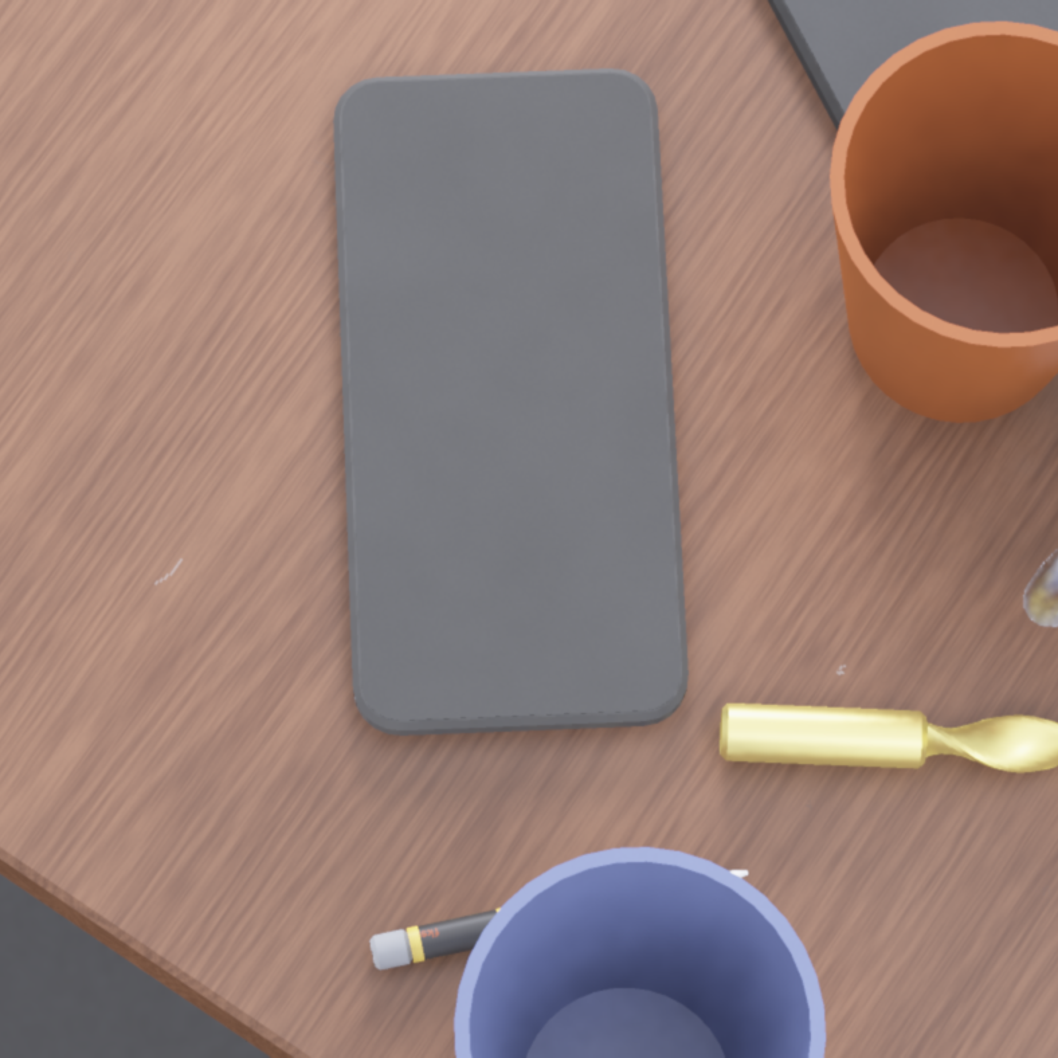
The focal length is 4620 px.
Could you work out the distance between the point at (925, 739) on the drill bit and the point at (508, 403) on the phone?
12.3cm
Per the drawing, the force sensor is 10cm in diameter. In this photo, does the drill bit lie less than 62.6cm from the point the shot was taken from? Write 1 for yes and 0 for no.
0
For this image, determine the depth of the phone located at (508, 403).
106.1cm
